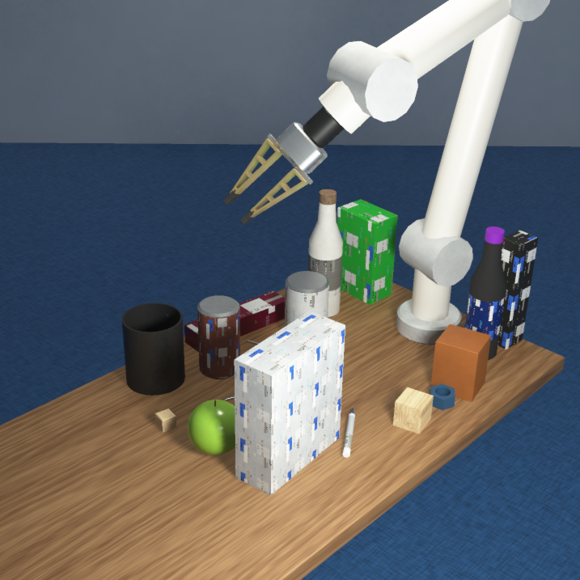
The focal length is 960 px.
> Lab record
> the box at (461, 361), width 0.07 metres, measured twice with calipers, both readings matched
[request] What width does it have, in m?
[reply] 0.07
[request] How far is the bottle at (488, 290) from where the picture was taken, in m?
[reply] 1.29
